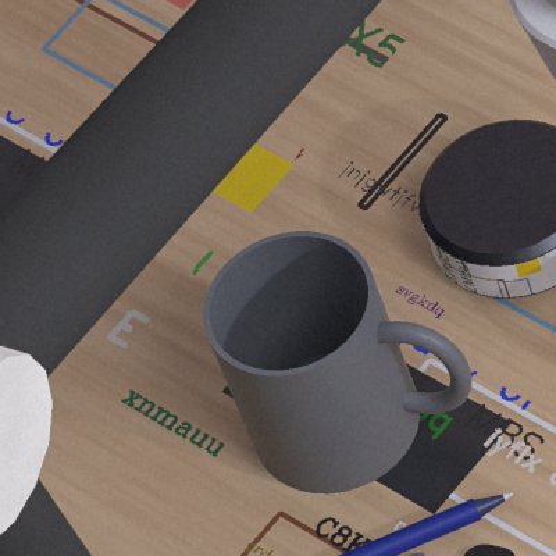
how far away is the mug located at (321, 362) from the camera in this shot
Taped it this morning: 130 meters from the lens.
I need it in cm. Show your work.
130 meters can't be right, so I'll go by the picture.
Actual size ≈ 12.4 cm
Opposite edges: (227, 262), (404, 454)
Size in pixels = √((404 - 227)² + (454 - 262)²) = 261 px
Focal length ≈ 5590 px
Depth = focal length · actual size / size in pixels = 5590 · 12.4 / 261 = 265.6 cm
